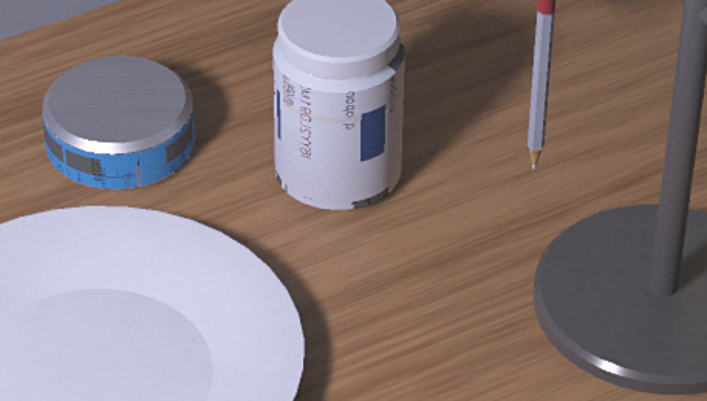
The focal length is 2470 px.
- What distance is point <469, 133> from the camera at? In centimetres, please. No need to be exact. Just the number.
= 142
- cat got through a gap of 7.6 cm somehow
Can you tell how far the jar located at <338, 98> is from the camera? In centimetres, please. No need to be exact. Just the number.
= 131
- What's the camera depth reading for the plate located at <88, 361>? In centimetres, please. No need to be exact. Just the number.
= 127
